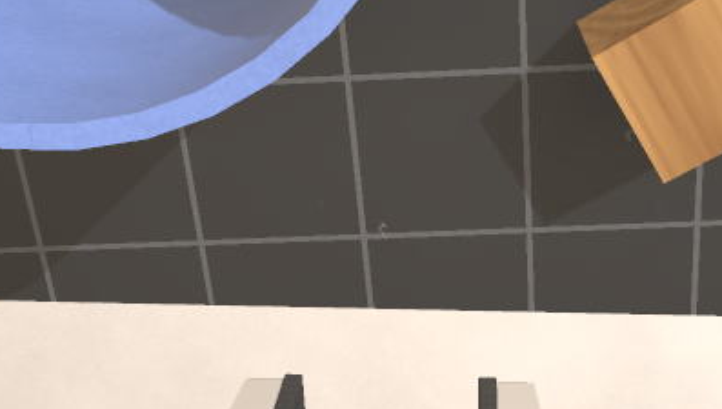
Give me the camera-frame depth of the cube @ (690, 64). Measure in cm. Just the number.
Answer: 15.4
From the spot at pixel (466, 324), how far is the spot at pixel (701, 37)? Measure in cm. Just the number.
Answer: 9.2
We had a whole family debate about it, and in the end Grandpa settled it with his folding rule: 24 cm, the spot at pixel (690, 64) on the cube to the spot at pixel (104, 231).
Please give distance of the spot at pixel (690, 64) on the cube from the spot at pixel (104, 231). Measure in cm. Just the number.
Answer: 24
